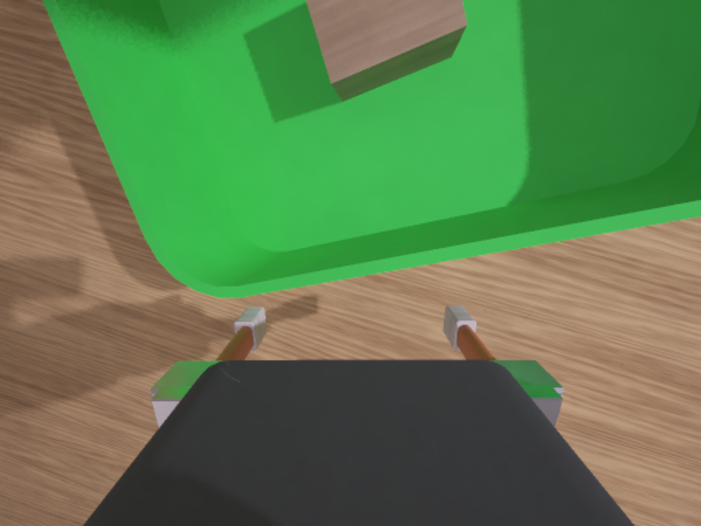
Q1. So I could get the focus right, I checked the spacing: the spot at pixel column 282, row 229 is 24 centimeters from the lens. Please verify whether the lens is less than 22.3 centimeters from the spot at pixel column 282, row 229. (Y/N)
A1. N.

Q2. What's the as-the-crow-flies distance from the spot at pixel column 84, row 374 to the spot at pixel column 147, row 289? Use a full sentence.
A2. As the crow flies, the spot at pixel column 84, row 374 to the spot at pixel column 147, row 289 is 16.1 centimeters.

